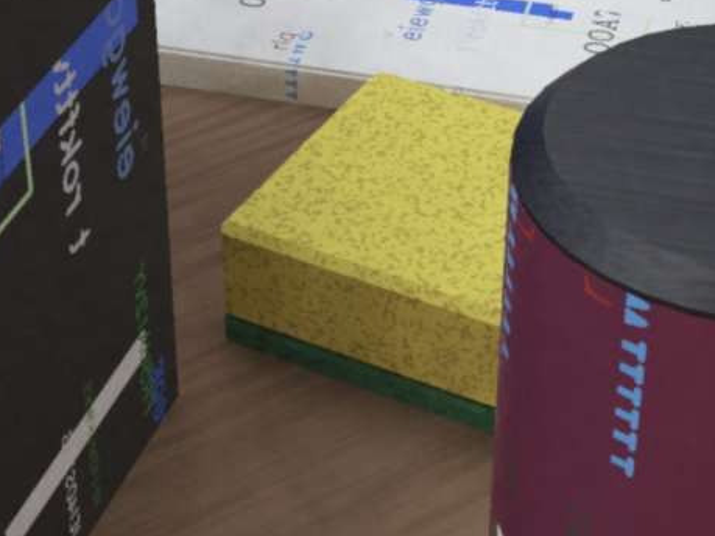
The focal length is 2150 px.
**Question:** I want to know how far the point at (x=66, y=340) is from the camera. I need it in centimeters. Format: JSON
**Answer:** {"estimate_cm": 36}

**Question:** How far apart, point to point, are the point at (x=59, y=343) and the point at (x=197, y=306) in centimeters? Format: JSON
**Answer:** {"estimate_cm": 8.7}

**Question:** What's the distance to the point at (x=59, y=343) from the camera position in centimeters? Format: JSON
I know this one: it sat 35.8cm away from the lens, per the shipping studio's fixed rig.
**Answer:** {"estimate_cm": 35.8}

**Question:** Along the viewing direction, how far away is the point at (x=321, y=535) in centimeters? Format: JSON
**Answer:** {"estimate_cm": 39}

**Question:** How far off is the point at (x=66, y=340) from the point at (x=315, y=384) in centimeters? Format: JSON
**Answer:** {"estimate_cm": 7.6}

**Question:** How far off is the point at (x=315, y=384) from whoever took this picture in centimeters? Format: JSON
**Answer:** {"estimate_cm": 42.4}

